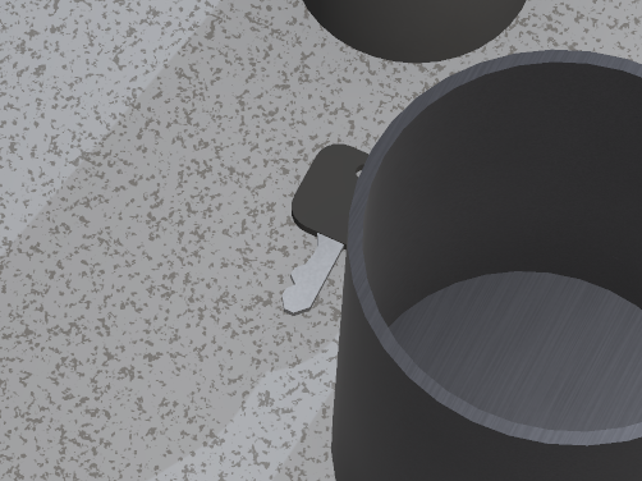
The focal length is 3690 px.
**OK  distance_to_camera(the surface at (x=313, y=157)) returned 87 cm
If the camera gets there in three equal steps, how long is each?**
29 cm

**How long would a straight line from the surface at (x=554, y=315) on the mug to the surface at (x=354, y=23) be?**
8.6 cm

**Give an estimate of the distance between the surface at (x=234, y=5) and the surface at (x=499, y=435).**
19.3 cm

